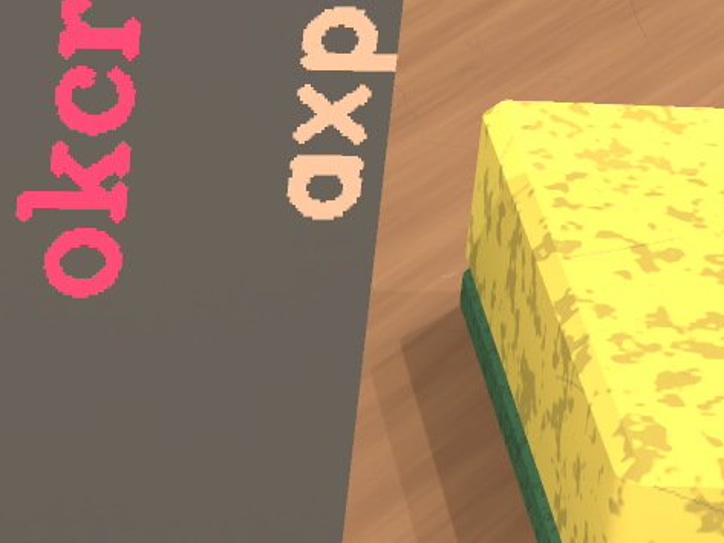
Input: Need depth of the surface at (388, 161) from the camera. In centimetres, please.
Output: 54 cm
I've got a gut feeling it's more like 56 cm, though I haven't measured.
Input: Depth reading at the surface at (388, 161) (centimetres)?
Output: 54 cm
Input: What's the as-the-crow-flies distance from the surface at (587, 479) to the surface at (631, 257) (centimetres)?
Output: 4 cm
